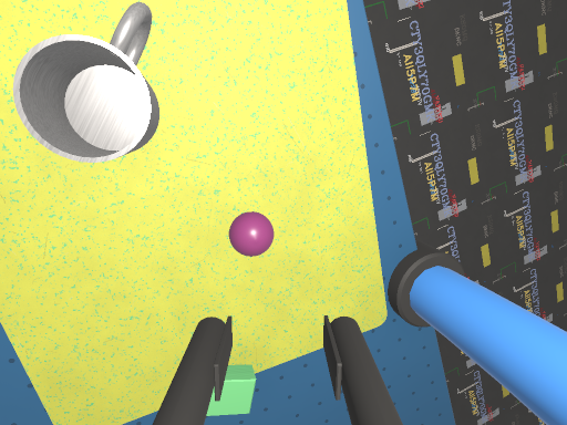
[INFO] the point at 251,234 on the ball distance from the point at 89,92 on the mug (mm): 164
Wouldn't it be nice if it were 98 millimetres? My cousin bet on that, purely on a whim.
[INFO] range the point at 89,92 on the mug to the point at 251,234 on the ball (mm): 164
